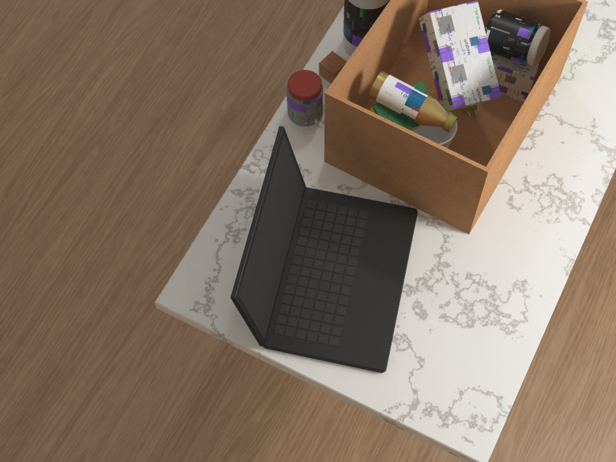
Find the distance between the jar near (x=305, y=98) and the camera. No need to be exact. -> ~176 centimetres
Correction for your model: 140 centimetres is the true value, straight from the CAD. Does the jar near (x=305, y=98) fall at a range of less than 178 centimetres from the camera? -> Yes
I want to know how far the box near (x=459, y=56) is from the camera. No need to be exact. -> ~136 centimetres
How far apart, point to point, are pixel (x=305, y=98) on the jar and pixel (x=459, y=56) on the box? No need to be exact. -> ~23 centimetres
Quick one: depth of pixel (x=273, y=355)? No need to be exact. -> ~130 centimetres
